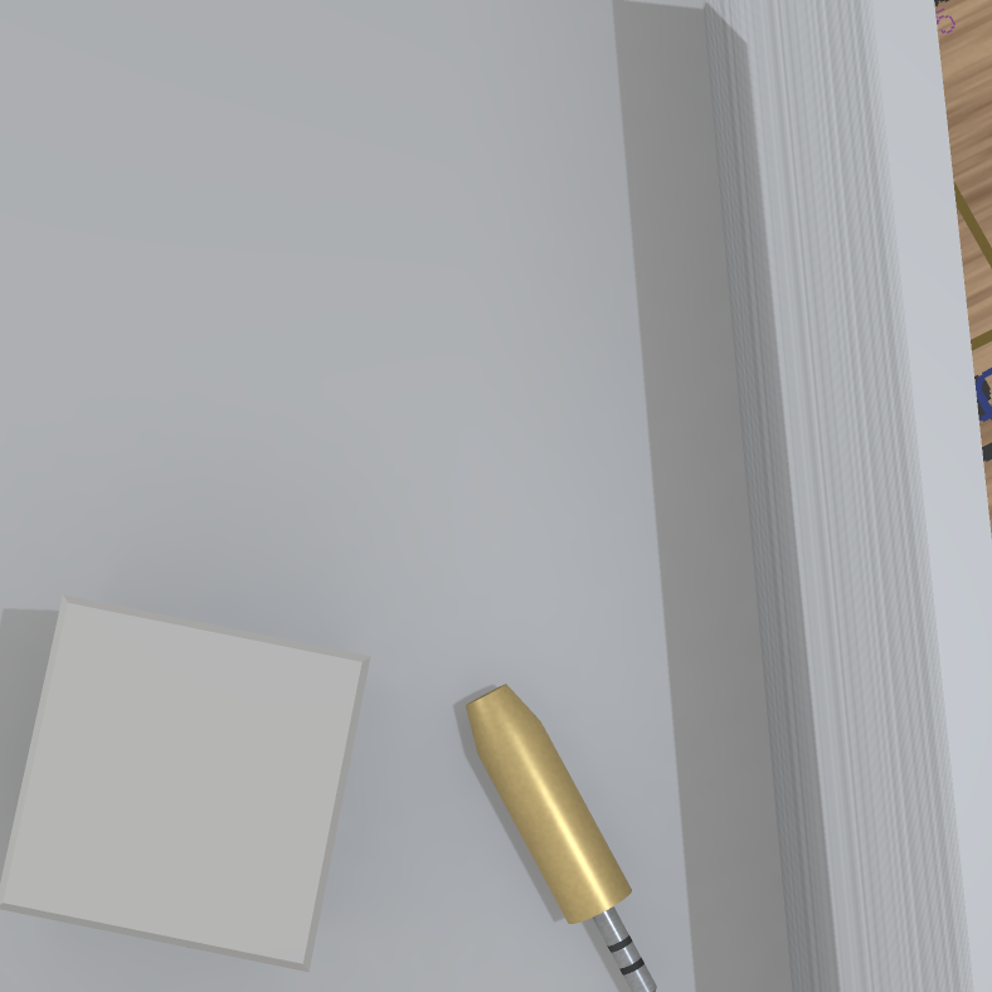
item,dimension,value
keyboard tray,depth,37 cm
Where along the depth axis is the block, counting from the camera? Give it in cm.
Its depth is about 22 cm.
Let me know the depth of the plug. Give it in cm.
About 25 cm.
